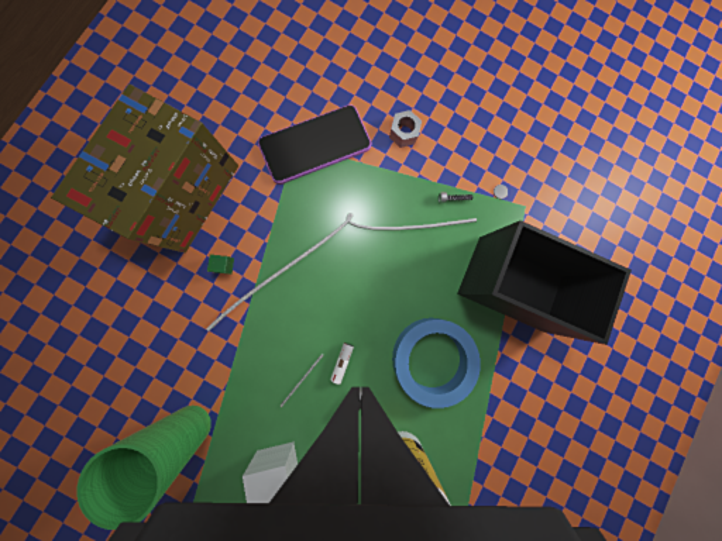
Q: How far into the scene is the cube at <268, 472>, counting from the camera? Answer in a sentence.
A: It's 28.9 centimetres away.
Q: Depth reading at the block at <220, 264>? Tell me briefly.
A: Around 32.9 centimetres.
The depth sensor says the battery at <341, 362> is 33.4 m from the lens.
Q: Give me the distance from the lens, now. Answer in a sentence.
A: 33.4 m can't be right. It looks like about 33.4 centimetres.
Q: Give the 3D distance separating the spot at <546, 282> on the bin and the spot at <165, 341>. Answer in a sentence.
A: They're about 52 centimetres apart.
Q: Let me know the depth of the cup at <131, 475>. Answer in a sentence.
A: It's 26.6 centimetres away.
